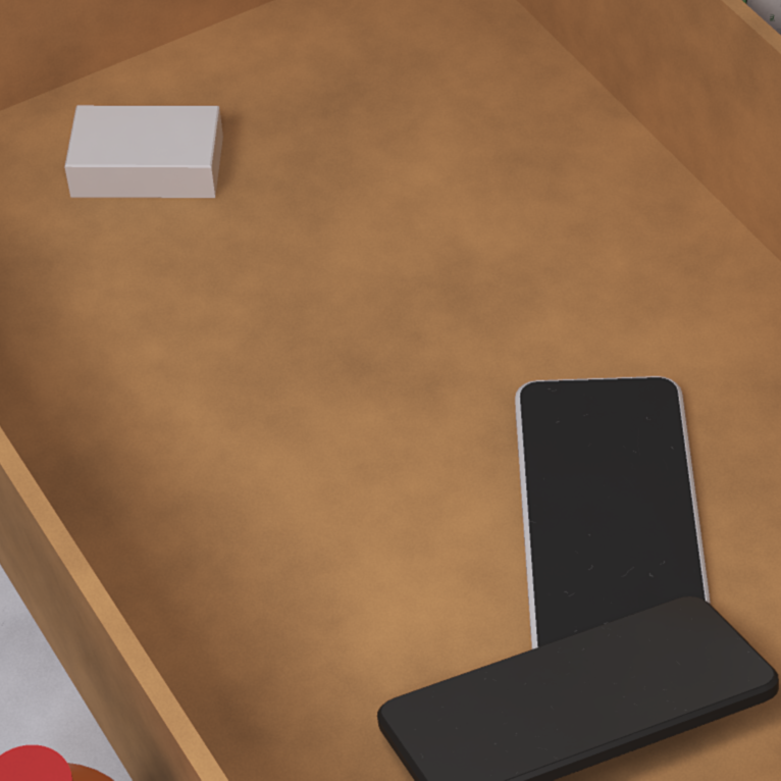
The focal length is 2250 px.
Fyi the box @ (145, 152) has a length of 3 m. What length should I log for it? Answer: Roughly 3 inches. The 3 m figure must have the wrong number or unit.
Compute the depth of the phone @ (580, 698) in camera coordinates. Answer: 34.7 inches
